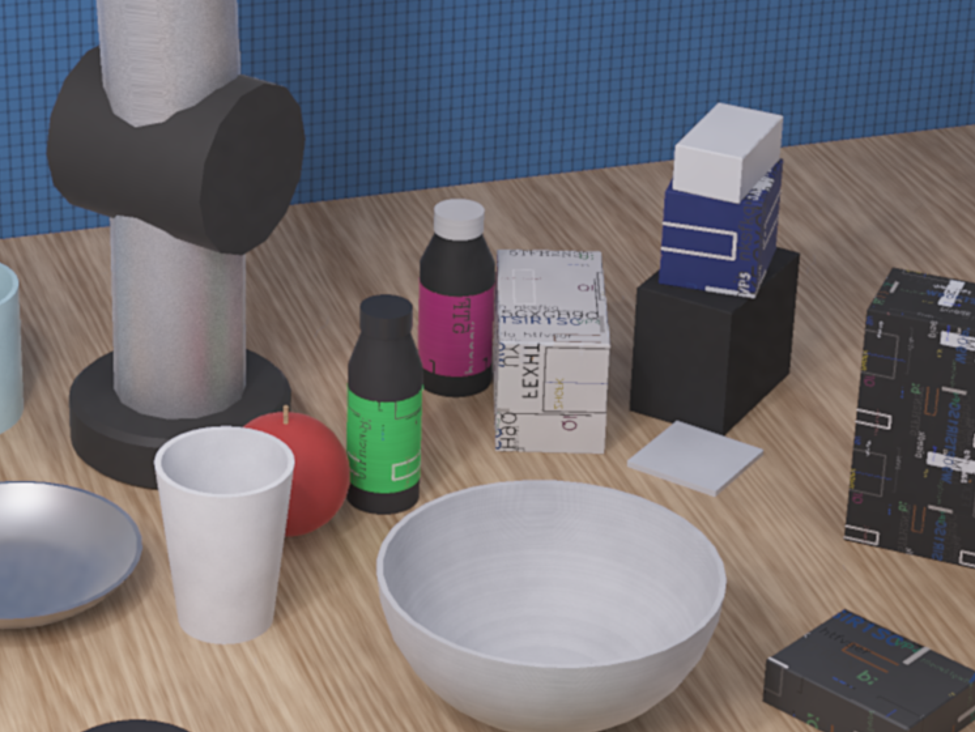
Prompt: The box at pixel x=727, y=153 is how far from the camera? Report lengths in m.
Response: About 1.78 m

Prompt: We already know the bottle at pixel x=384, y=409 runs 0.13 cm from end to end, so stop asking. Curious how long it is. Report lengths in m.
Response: 0.13 cm can't be right. It looks like about 0.13 m.

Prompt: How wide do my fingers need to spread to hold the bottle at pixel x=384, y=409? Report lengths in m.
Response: About 0.04 m

